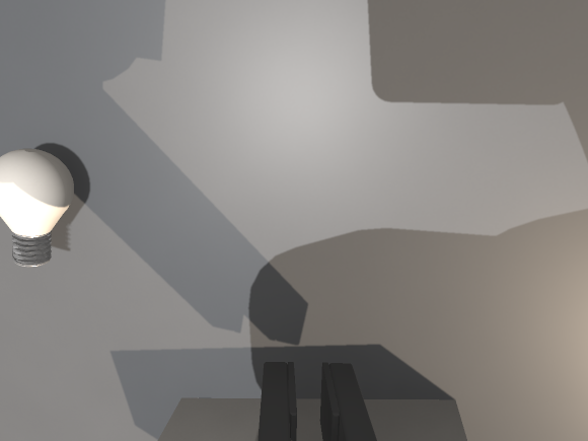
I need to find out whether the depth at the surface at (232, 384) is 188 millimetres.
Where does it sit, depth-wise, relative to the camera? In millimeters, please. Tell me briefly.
Looks like 160 millimetres.
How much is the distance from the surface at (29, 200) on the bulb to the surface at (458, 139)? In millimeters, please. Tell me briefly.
Looks like 128 millimetres.
